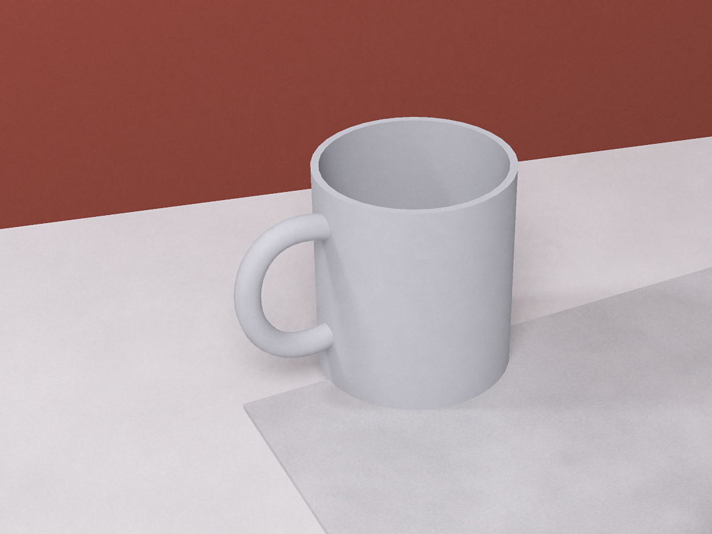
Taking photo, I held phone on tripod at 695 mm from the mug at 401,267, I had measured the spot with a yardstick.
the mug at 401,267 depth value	695 mm
